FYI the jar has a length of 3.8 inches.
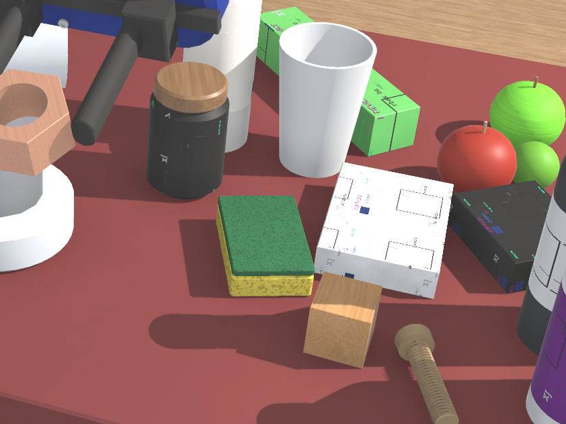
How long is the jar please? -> 3.8 inches
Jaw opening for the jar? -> 2.1 inches
